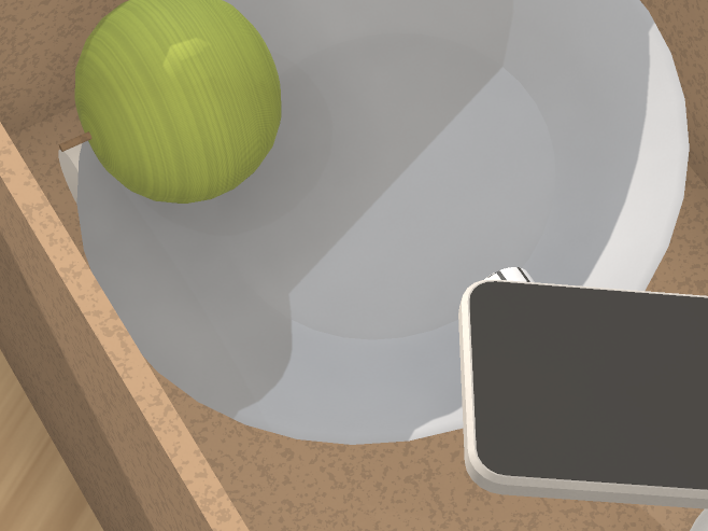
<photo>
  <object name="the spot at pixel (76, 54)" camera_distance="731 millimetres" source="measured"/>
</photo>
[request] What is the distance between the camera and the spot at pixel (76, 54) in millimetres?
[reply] Along the camera's viewing axis, the spot at pixel (76, 54) is 731 millimetres out.
